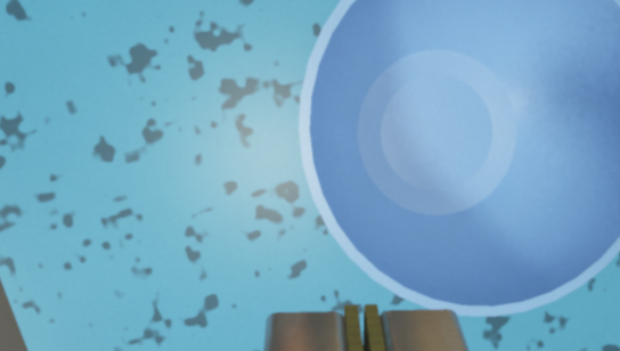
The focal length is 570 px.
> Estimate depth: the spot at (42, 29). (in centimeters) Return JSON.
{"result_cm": 19.2}
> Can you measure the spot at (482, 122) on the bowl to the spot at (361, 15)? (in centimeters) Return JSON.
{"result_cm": 6.5}
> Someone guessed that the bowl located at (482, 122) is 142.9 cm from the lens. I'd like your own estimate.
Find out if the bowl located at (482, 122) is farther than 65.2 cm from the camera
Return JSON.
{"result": false}
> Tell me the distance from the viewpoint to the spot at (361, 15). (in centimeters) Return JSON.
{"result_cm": 17.7}
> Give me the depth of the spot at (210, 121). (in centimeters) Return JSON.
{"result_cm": 20}
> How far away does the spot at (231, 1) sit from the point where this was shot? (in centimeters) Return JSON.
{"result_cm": 20}
